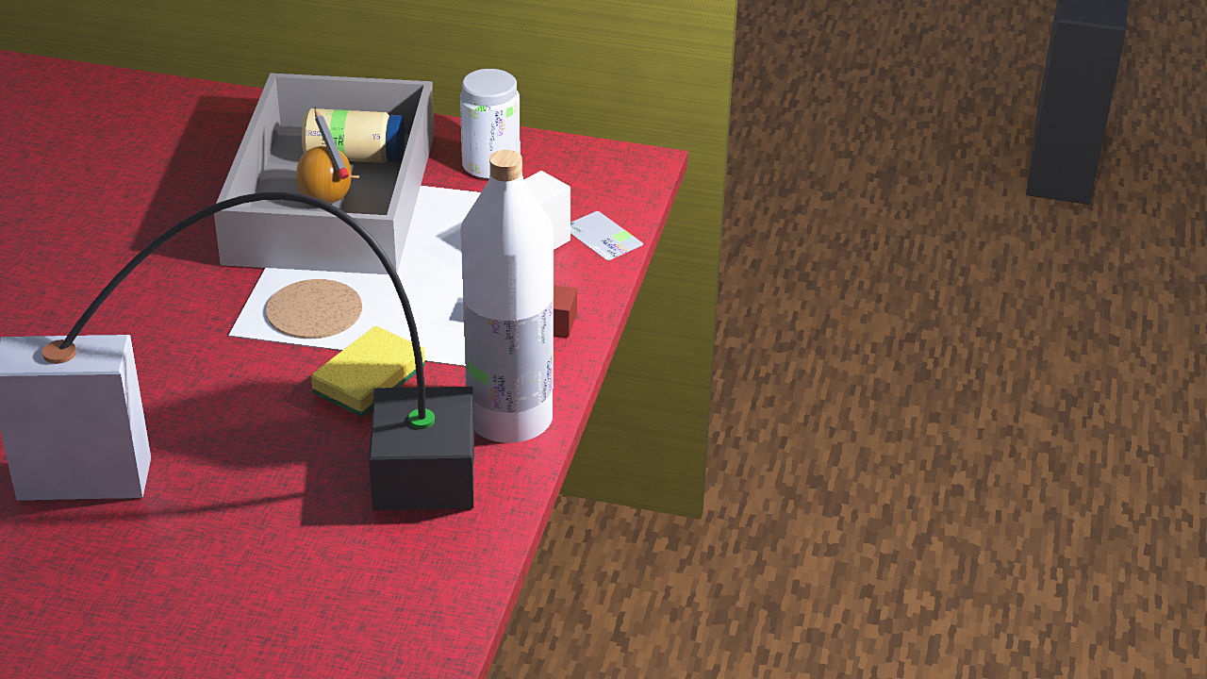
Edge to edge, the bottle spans 0.09 m.
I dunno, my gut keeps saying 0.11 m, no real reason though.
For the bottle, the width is 0.09 m.
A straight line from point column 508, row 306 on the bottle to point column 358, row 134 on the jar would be 0.54 m long.
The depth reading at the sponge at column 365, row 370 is 1.98 m.
